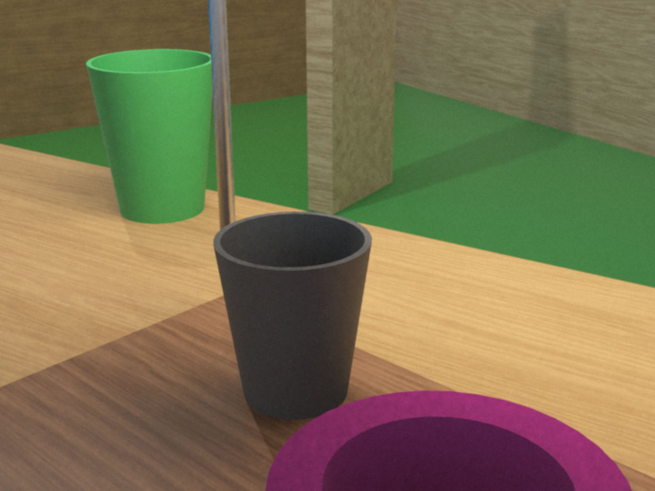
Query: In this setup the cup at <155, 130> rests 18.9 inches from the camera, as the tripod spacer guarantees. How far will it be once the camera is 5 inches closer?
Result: 13.9 inches
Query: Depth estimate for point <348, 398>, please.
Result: 12.5 inches
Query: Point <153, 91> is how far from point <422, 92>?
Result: 106.7 inches
